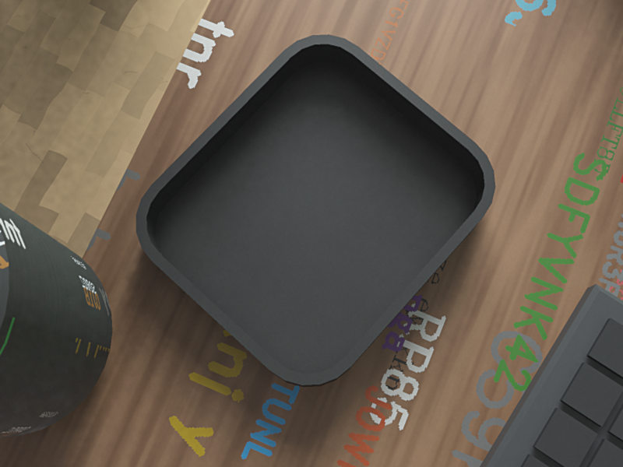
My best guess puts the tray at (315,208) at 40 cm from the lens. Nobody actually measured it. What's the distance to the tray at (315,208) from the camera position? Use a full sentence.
Relative to the camera, the tray at (315,208) sits at a depth of 31.2 cm.
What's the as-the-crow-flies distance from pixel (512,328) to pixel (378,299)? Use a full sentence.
Measured point to point, pixel (512,328) and pixel (378,299) are 5.2 cm apart.
